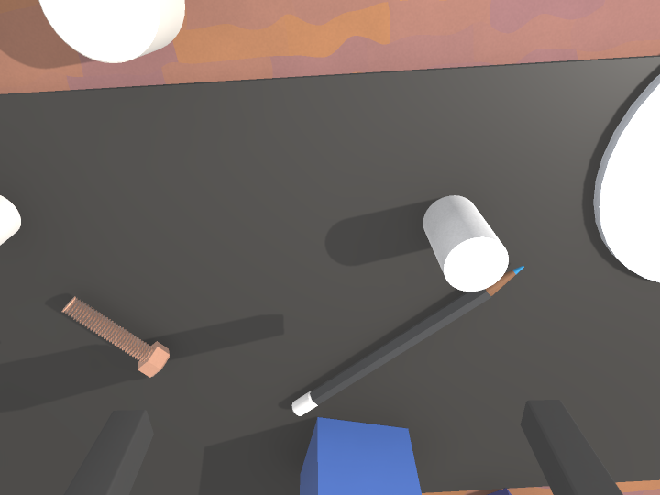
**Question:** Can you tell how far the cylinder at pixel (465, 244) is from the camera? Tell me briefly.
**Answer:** The depth is 14 centimeters.

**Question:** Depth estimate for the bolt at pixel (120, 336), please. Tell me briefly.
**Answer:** Somewhere near 19 centimeters.

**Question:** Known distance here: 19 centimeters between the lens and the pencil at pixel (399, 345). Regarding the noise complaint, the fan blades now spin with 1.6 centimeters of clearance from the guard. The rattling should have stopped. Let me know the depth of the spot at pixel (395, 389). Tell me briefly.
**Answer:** The camera is 21 centimeters from the spot at pixel (395, 389).

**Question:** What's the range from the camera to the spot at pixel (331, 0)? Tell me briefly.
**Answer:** That's 13 centimeters.

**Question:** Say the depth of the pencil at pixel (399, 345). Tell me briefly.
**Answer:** From what you told me, 19 centimeters.

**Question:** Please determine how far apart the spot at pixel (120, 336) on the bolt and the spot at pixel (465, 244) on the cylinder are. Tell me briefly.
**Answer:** It comes to 14 centimeters.

